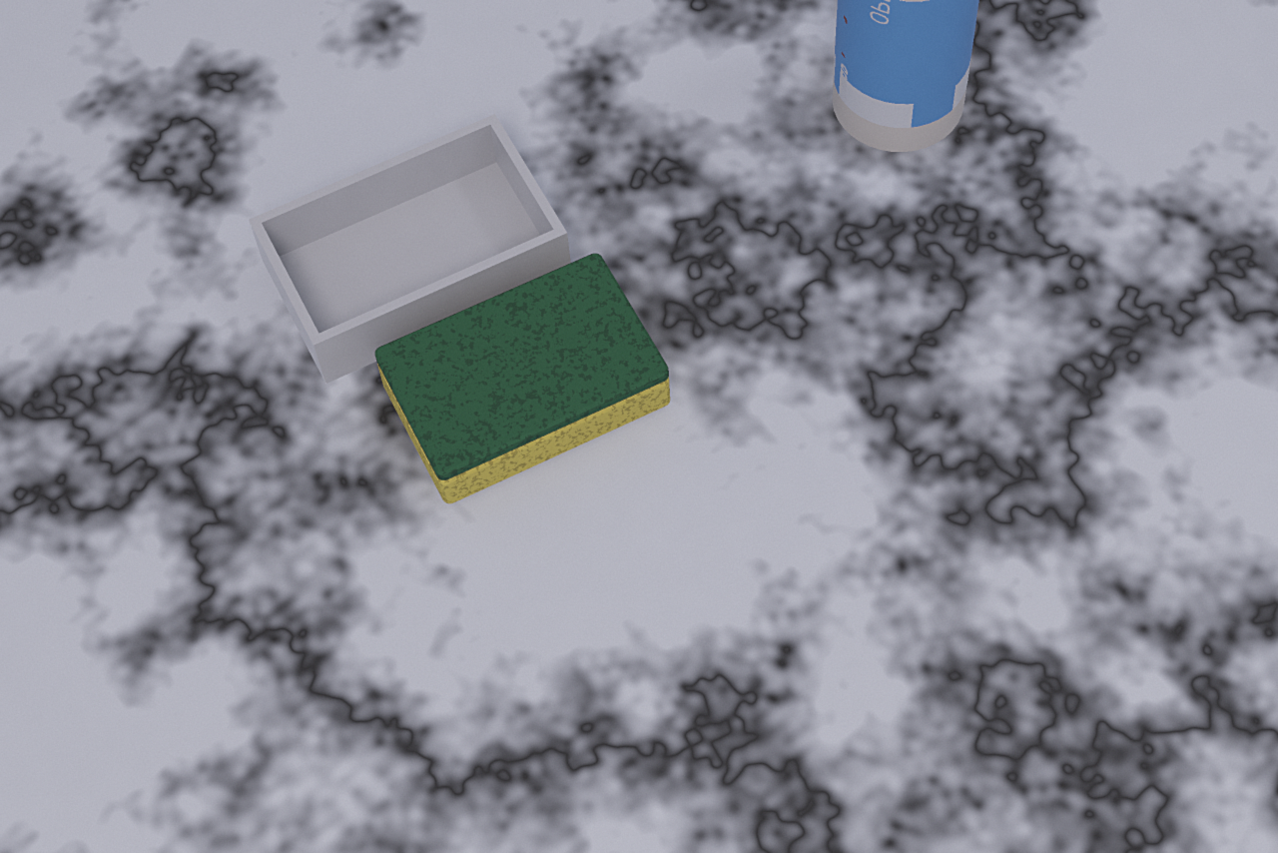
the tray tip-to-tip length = 101mm
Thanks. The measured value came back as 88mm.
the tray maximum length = 88mm
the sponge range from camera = 659mm
